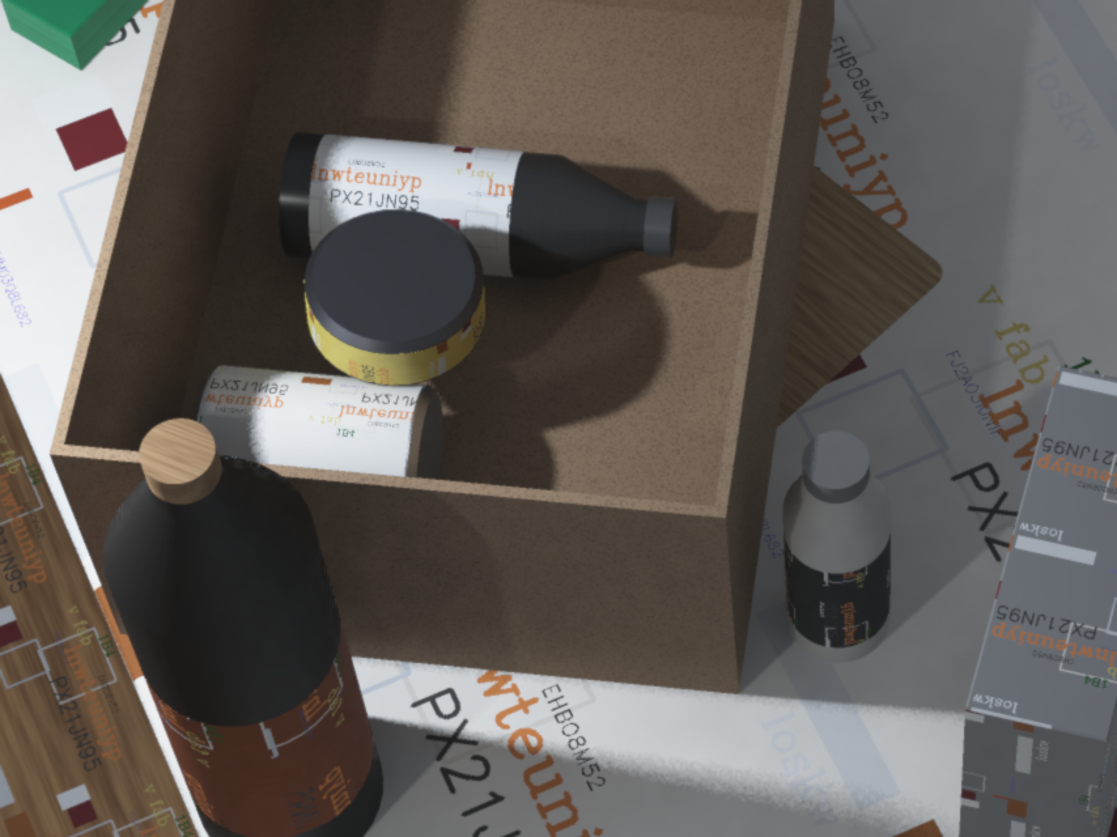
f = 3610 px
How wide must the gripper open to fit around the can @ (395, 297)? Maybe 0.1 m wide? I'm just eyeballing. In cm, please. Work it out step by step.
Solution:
Depth ≈ 170.7 cm
Edges: (305, 297), (484, 297)
Size in pixels = 484 - 305 = 179 px
Actual size = depth × size in pixels / focal length = 170.7 × 179 / 3610 = 8.5 cm
